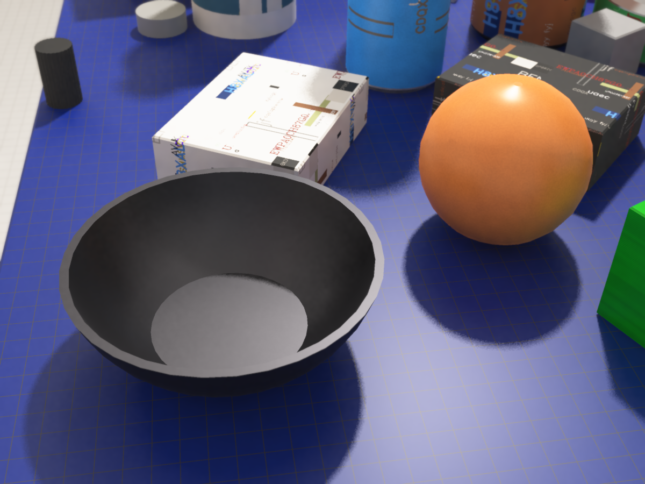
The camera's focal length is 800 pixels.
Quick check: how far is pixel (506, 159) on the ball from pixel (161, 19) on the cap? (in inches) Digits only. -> 10.4
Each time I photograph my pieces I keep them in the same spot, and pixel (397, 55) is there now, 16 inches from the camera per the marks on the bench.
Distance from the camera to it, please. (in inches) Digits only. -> 16
